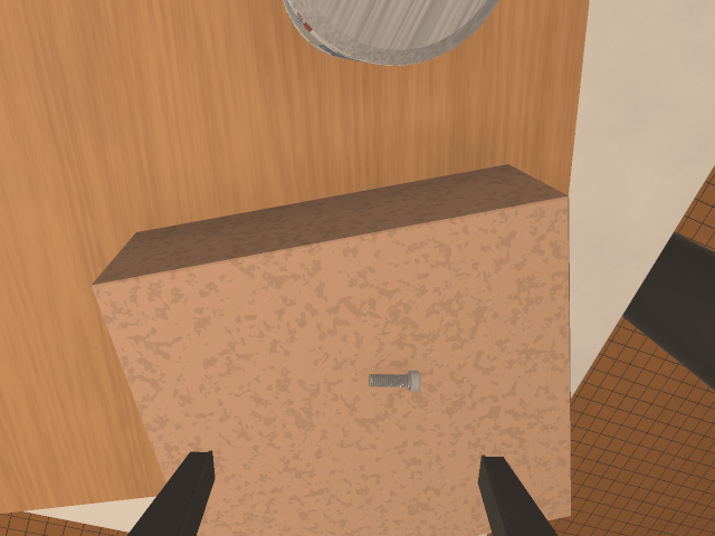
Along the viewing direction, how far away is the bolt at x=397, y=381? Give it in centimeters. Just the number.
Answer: 24
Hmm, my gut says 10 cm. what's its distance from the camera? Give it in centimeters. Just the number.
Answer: 24
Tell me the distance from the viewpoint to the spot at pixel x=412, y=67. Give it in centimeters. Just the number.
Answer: 27
